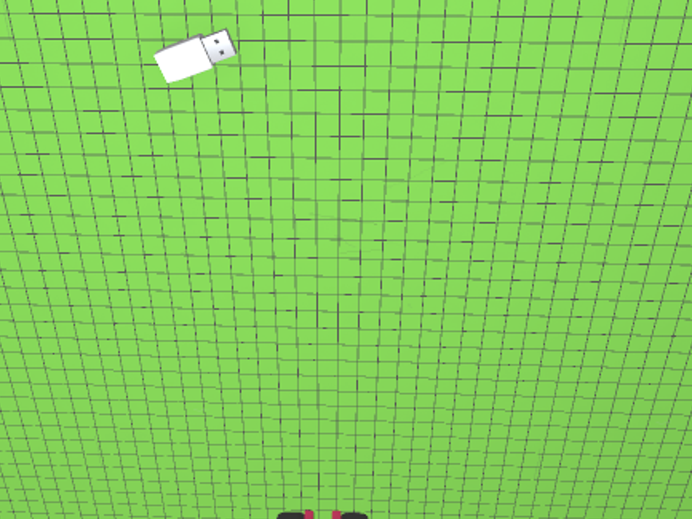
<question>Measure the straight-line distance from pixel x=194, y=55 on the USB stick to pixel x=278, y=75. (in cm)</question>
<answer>4 cm</answer>
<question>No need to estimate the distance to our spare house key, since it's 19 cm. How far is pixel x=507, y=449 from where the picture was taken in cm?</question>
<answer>45.7 cm</answer>
